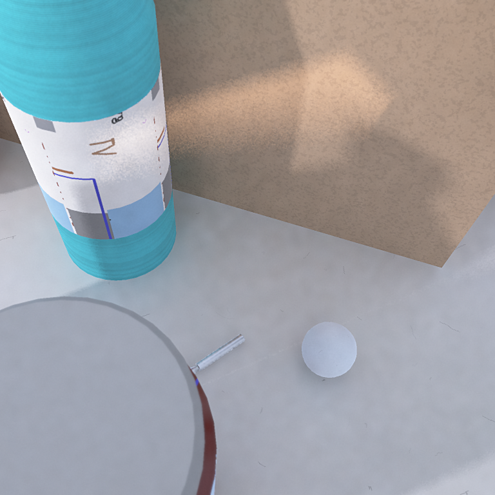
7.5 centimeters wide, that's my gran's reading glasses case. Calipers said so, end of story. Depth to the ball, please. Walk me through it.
Actual span ≈ 2.5 cm
Edges: (301, 349), (356, 349)
Span in pixels = 356 - 301 = 55 px
Focal length ≈ 550 px
Distance = focal length · actual span / span in pixels = 550 · 2.5 / 55 = 25.0 cm
